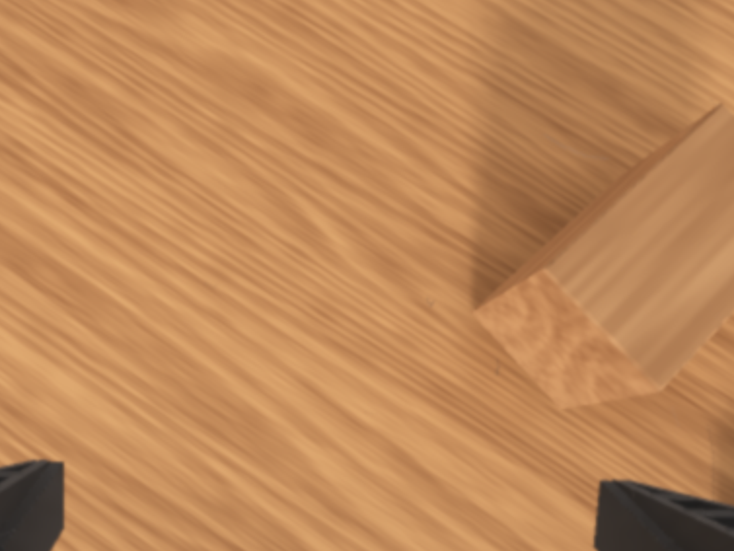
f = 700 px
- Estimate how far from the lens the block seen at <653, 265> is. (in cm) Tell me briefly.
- The block seen at <653, 265> has a depth from the camera of 18.2 cm.
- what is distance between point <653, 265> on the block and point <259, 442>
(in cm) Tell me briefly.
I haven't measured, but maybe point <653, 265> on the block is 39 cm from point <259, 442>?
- The Euclidean distance from point <653, 265> on the block to point <259, 442> measures 11.4 cm.
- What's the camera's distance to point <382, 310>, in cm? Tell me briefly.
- Point <382, 310> has a depth from the camera of 21.8 cm.
